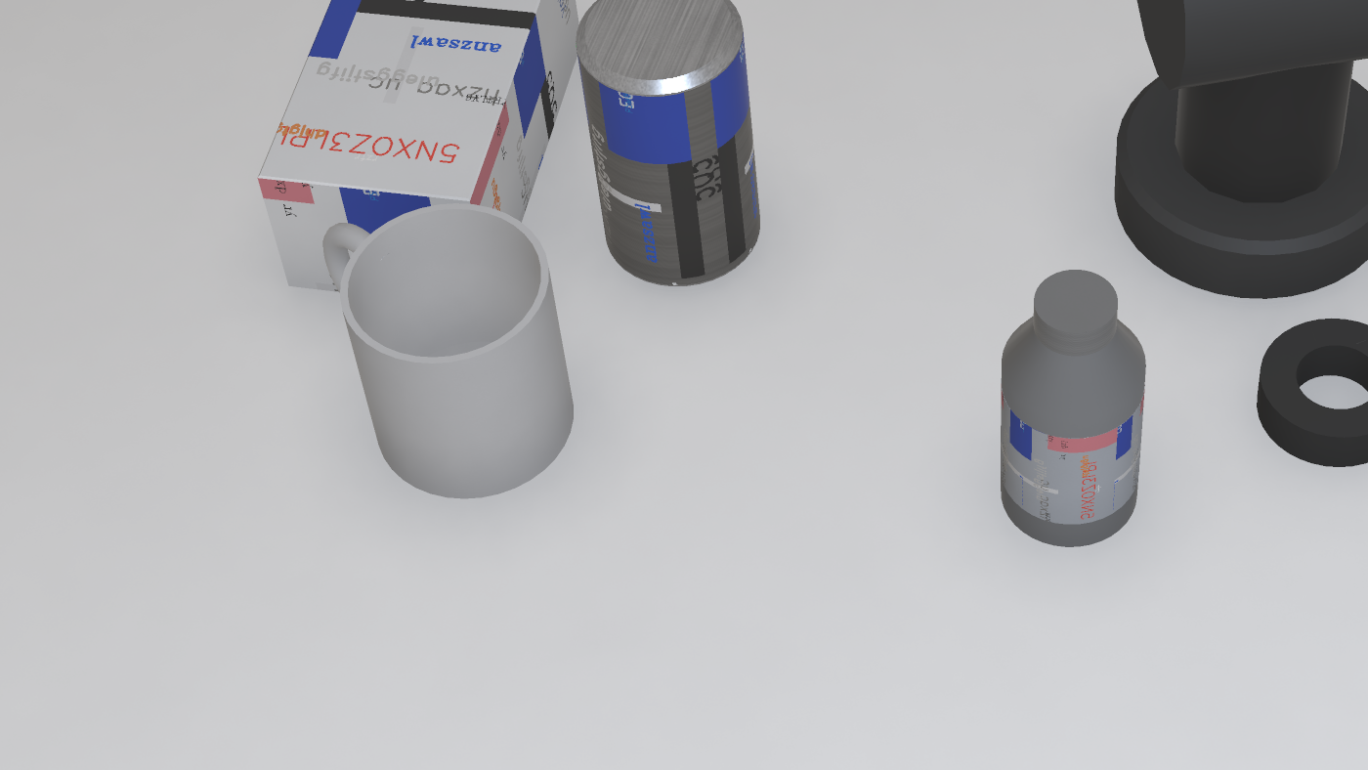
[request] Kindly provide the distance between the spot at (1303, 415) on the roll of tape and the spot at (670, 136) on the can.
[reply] around 27 cm
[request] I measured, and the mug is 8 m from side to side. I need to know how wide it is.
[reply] Roughly 8 cm. The 8 m figure must have the wrong number or unit.
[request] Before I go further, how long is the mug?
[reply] around 12 cm
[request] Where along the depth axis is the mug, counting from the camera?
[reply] around 118 cm
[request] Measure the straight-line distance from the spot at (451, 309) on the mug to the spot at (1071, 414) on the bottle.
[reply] around 27 cm
